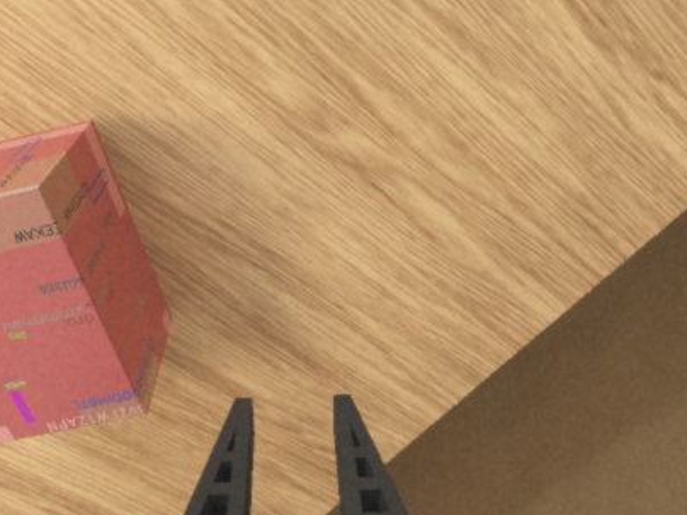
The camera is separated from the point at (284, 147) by 28.2 cm.
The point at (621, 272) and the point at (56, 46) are 49 cm apart.
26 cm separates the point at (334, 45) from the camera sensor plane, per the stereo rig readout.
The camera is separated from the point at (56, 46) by 25.2 cm.
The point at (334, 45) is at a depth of 26 cm.
